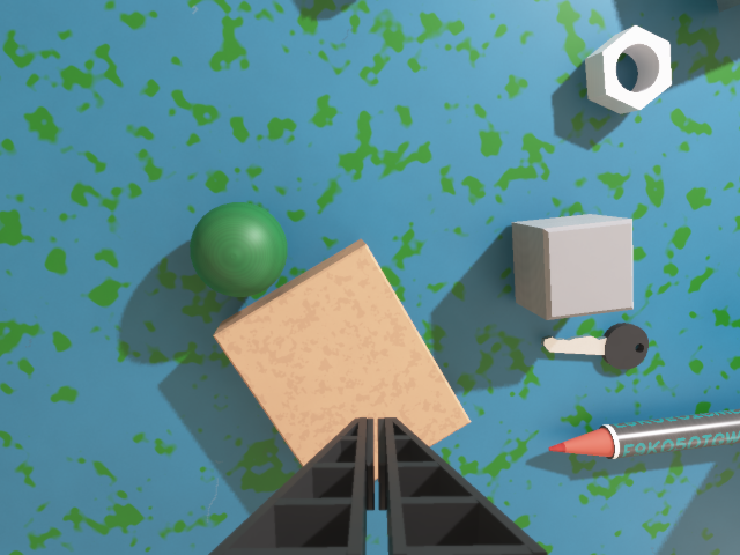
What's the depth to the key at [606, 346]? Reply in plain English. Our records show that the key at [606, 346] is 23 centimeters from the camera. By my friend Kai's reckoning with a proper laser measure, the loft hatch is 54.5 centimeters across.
I'll go with the given 23 centimeters.
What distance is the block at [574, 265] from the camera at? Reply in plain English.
19.2 centimeters.
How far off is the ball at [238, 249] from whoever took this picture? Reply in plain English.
17.8 centimeters from the camera.
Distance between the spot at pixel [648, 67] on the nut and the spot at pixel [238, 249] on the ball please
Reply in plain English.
It comes to 16.5 centimeters.
